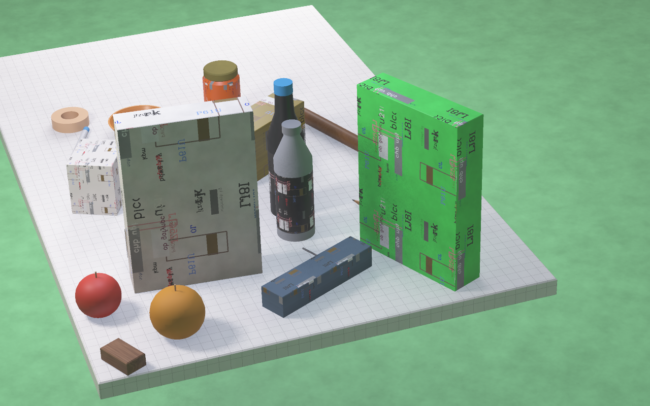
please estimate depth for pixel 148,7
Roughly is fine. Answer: 489cm
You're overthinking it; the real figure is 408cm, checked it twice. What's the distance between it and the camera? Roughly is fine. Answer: 408cm
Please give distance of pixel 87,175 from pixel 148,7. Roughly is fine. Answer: 200cm
